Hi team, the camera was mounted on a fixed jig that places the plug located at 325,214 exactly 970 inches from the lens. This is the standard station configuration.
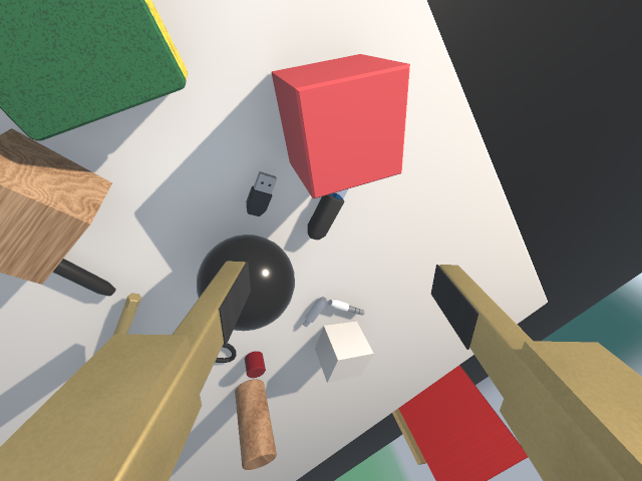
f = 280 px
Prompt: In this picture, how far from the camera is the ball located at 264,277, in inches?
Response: about 6.7 inches

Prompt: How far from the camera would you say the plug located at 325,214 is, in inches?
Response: It looks closer to 8.2 inches, so I'd double-check that 970 inches.

